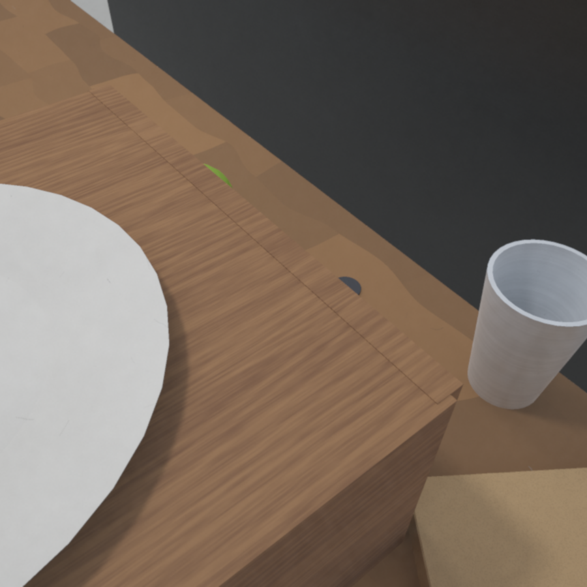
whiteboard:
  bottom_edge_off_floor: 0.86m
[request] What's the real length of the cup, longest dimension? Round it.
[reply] 0.11m
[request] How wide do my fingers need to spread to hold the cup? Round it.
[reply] 0.07m
